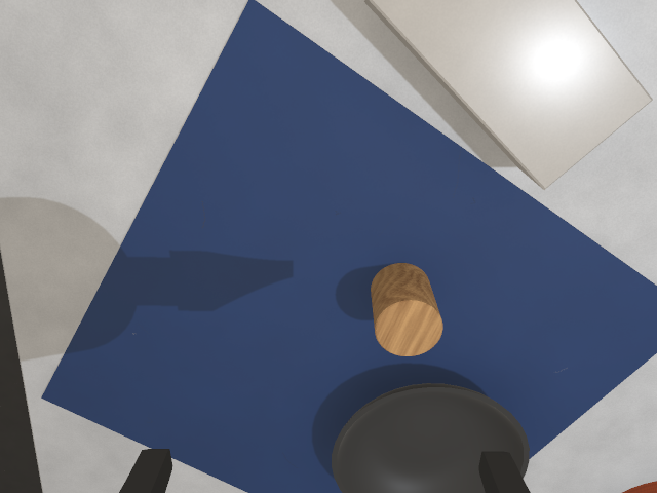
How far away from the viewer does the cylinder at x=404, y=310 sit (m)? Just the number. 0.21
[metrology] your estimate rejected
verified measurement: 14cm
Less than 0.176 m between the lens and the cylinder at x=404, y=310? Yep.
